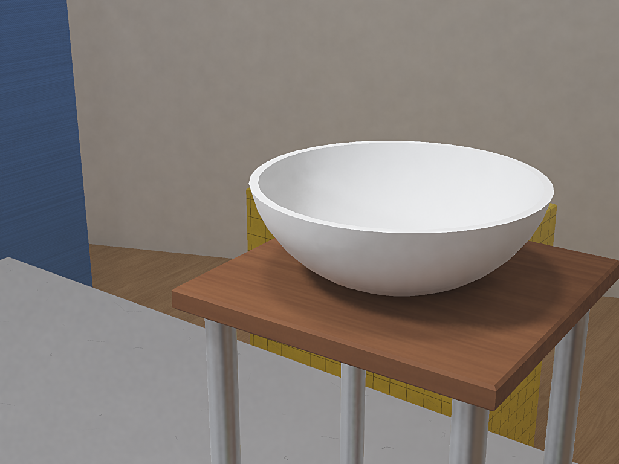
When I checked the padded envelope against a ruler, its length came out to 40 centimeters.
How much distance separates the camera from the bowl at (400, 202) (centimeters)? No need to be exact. 35 centimeters
